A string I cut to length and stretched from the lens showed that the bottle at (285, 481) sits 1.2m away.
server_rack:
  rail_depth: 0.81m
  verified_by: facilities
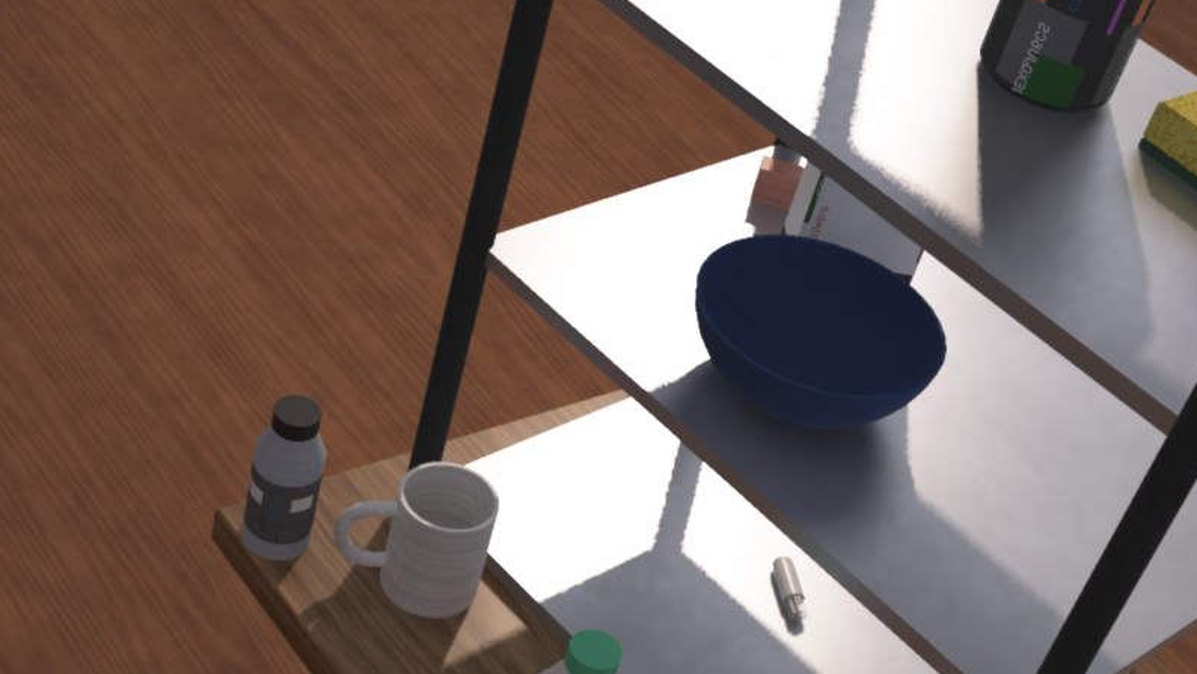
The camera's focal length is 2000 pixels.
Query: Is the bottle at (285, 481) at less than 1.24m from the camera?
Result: Yep
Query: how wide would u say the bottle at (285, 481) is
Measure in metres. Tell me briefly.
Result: 0.04m
